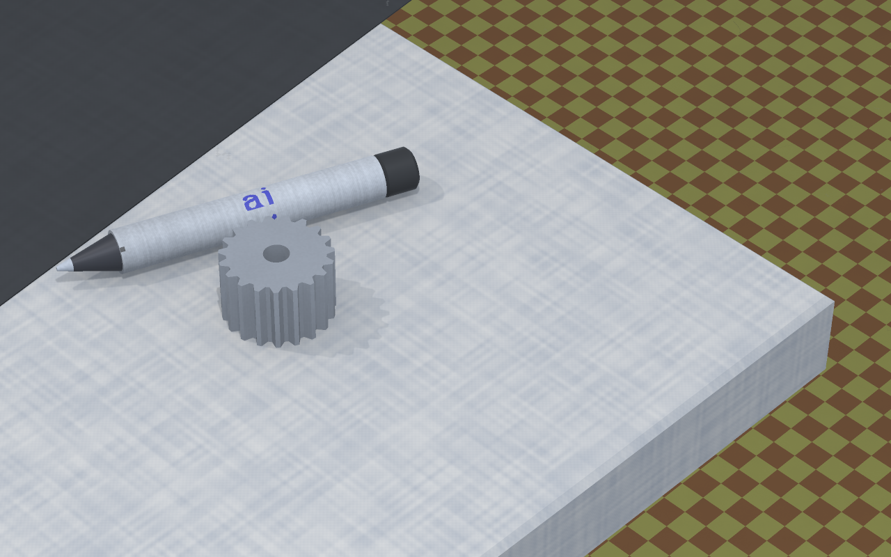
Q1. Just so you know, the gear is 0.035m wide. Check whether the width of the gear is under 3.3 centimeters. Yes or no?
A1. no

